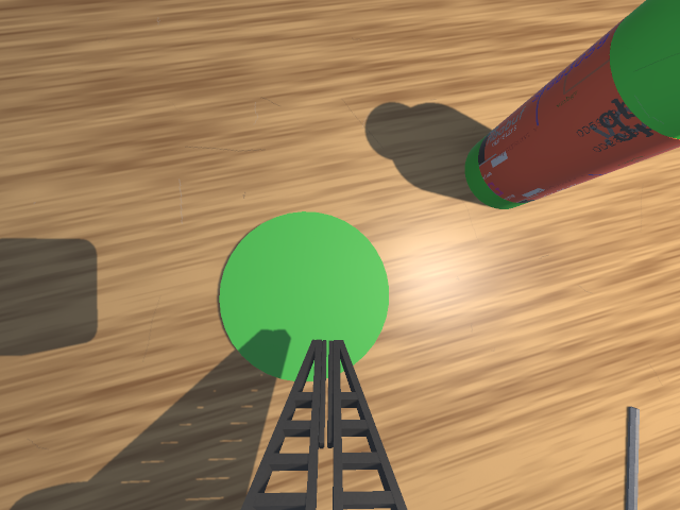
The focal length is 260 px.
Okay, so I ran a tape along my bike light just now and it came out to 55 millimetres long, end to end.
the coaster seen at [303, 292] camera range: 156 millimetres.
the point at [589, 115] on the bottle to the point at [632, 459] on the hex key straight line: 216 millimetres.
